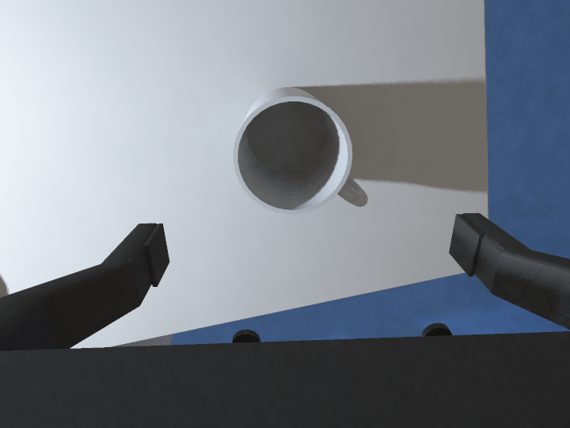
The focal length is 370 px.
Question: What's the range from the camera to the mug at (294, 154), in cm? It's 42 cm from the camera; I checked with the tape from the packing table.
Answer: 42

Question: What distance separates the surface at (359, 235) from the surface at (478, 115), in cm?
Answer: 19.4

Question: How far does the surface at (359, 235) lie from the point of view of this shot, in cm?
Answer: 46.7

